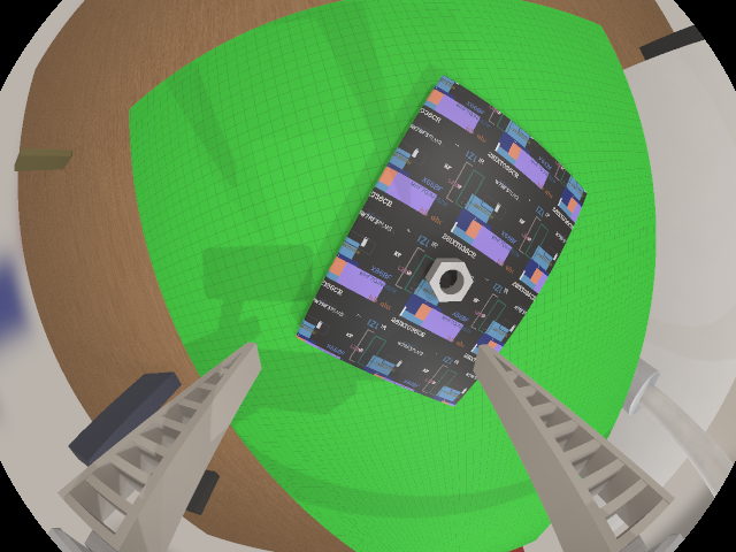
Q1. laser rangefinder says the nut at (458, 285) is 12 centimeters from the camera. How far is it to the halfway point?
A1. 6 centimeters

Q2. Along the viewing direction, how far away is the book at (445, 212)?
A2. 11.6 centimeters

